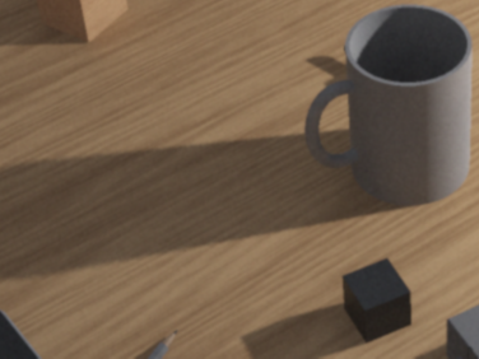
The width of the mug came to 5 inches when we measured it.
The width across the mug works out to 5 inches.
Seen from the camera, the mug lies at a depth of 45.7 inches.
